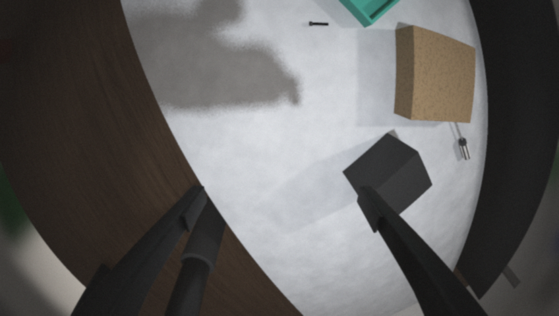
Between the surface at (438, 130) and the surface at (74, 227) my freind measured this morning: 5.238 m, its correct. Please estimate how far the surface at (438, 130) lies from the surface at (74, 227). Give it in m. 5.238
